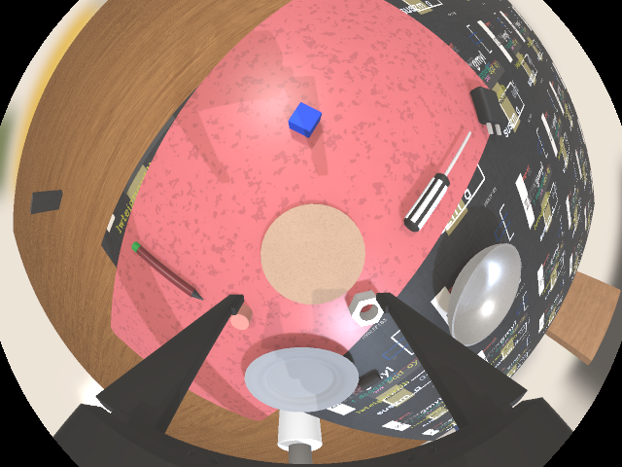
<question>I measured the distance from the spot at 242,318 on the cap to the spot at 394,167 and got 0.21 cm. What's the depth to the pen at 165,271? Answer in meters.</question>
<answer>0.181 m.</answer>
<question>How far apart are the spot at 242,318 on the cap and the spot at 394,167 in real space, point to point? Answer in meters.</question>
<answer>It looks closer to 0.211 m, so I'd double-check that 0.21 cm.</answer>
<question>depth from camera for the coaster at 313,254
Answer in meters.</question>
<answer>0.19 m.</answer>
